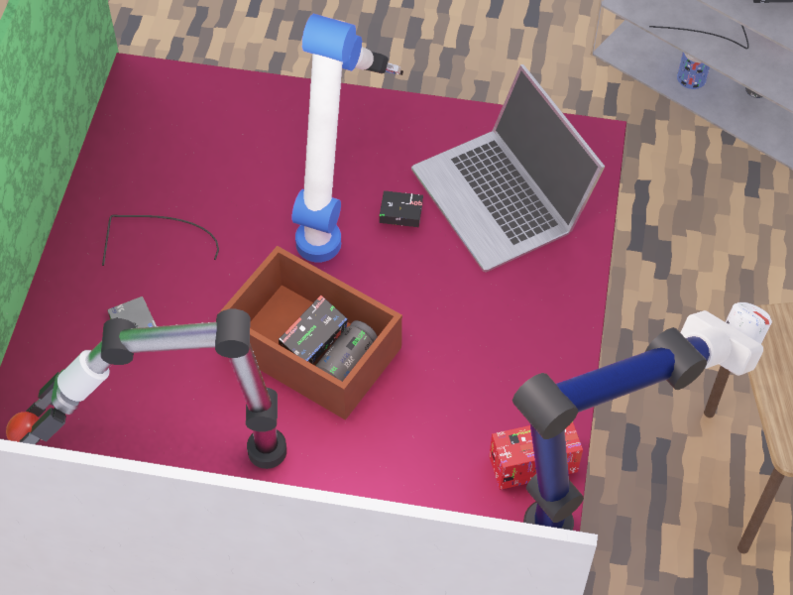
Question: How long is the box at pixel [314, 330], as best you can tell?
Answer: 12 centimetres.

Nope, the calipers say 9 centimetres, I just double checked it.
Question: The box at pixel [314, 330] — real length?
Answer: It's 9 centimetres long.

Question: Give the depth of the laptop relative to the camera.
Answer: It's 250 centimetres away.

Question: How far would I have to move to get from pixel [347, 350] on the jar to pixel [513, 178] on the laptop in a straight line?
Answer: It comes to 45 centimetres.

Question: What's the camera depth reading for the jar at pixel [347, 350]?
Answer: The camera is 226 centimetres from the jar at pixel [347, 350].

